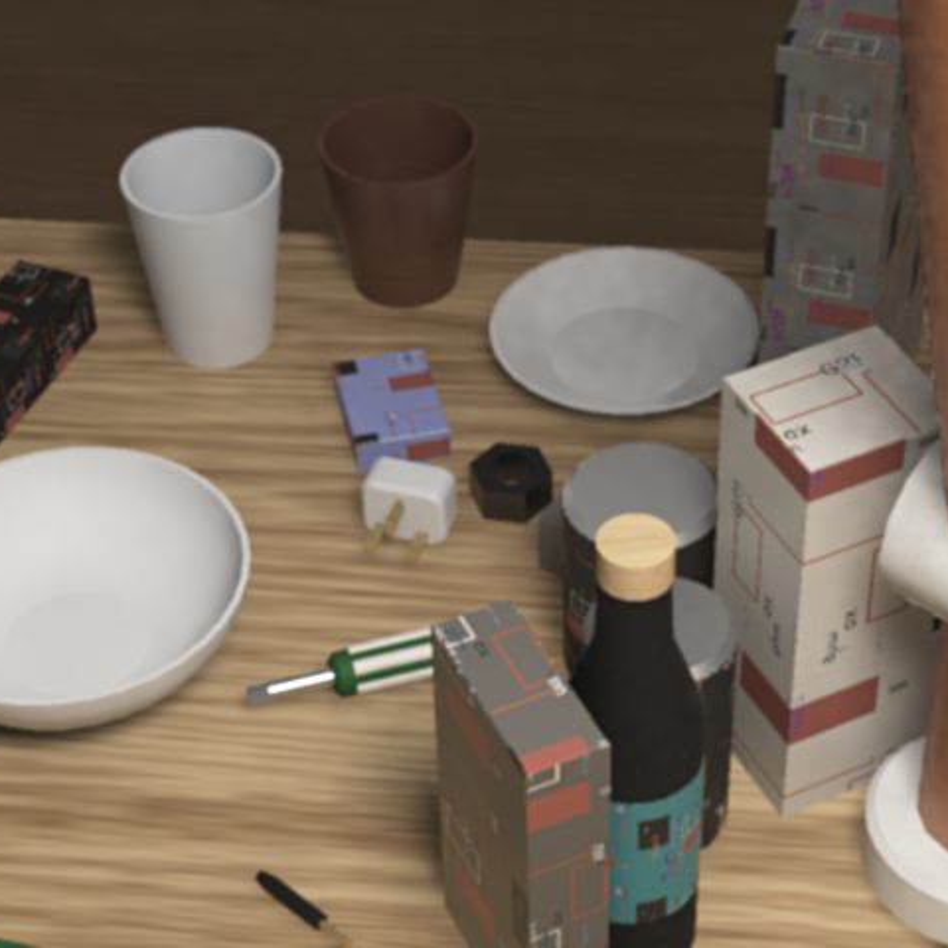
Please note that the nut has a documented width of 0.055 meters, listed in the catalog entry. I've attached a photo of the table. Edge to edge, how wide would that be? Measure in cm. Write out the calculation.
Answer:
Real size = 5.5 cm (your figure)
Answer: 5.5 cm
